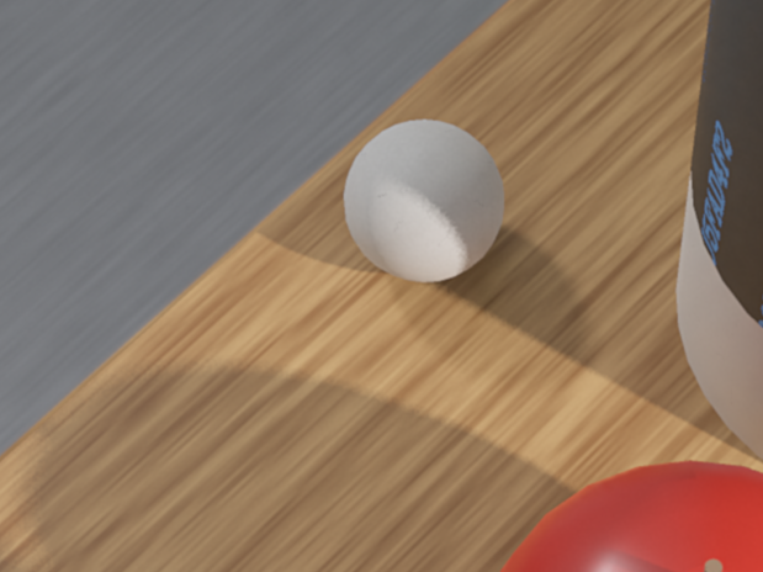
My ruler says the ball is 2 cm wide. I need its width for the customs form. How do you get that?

Real size ≈ 2.0 cm, as given
There's nothing to calculate: the width is 2.0 cm.
